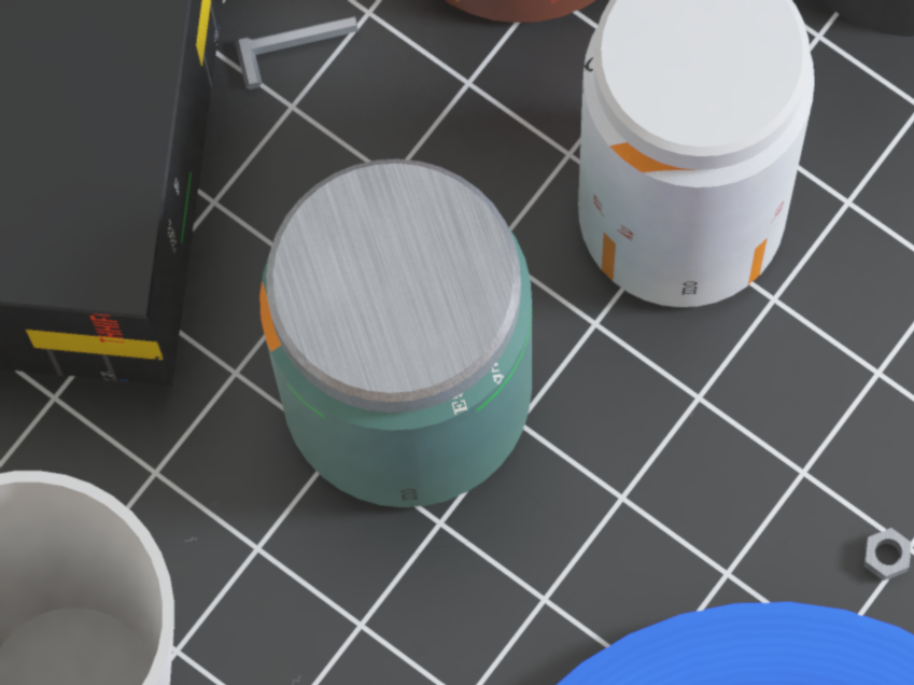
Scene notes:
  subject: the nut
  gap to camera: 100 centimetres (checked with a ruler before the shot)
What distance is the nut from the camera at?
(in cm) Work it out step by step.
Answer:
Depth ≈ 100.0 cm (given)
Answer: 100.0 cm
